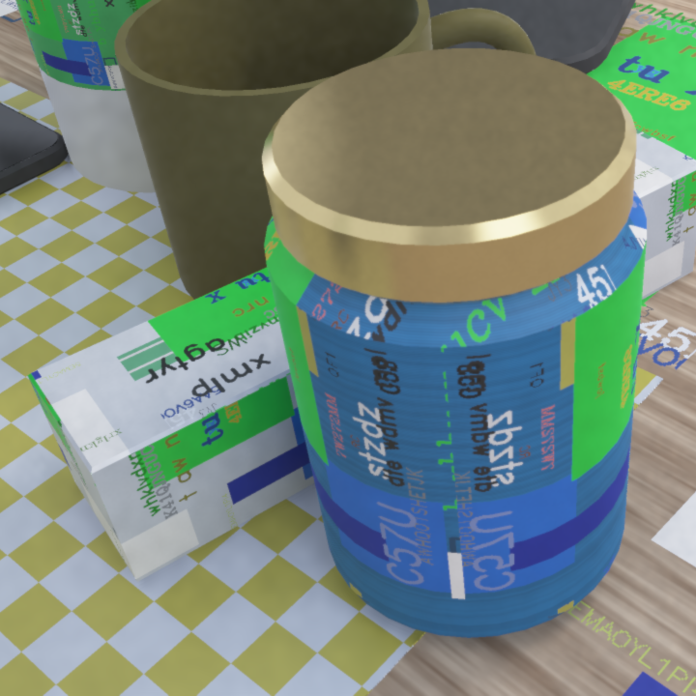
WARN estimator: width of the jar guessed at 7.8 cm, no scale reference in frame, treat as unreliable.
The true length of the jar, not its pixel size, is 11.9 cm.
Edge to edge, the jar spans 6.4 cm.
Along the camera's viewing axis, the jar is 16.6 cm out.
